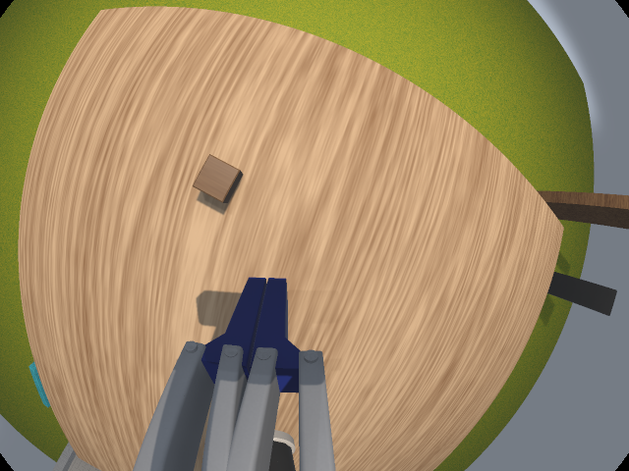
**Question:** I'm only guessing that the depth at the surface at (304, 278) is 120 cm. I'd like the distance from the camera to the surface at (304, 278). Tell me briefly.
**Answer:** It's roughly 26.4 cm from the lens.

